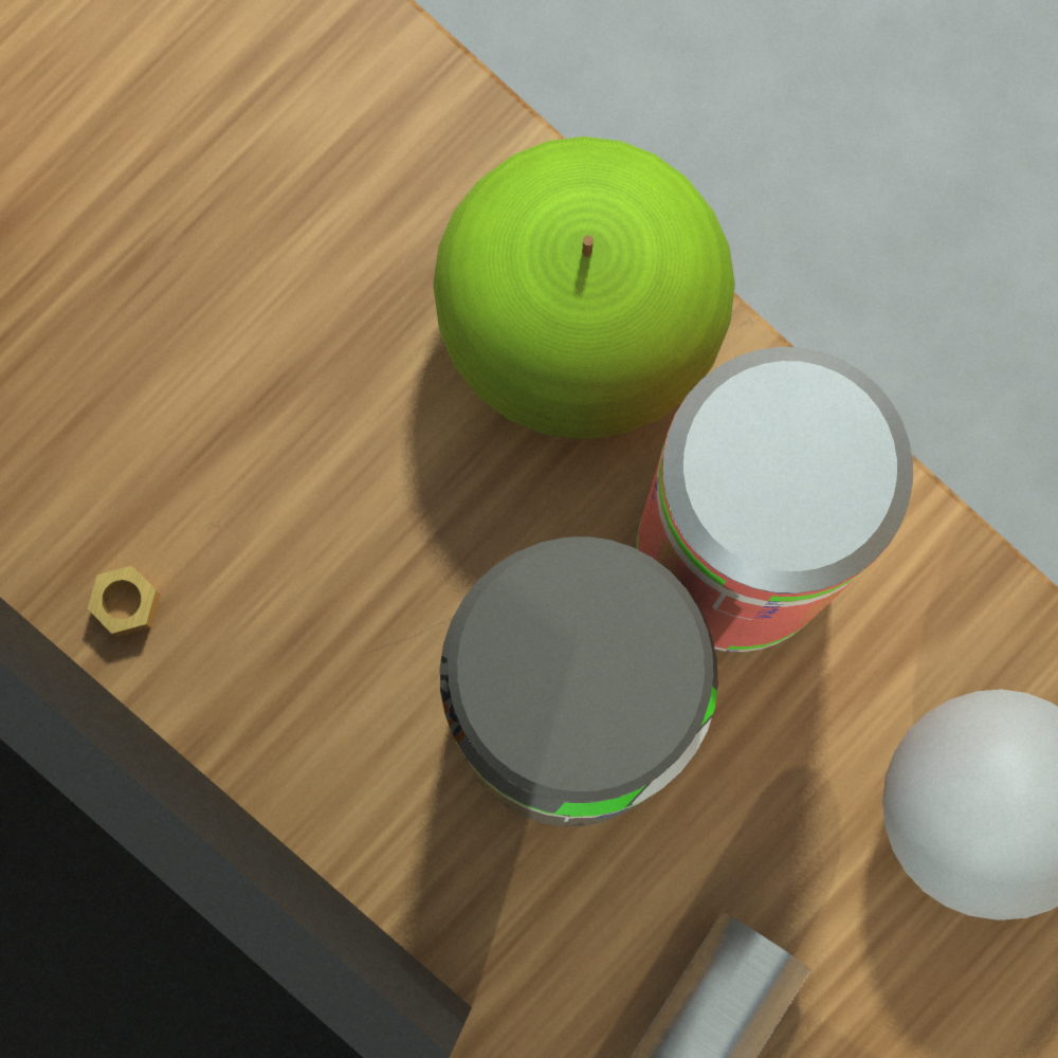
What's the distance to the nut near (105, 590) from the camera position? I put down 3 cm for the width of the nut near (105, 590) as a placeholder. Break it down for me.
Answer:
Real size ~ 1.9 cm
Edges: (97, 575), (149, 626)
Apparent size = sqrt((149 - 97)**2 + (626 - 575)**2) = 73 px
Focal length ~ 2330 px
Distance from the camera = focal length * real size / apparent size = 2330 * 1.9 / 73 = 60.6 cm
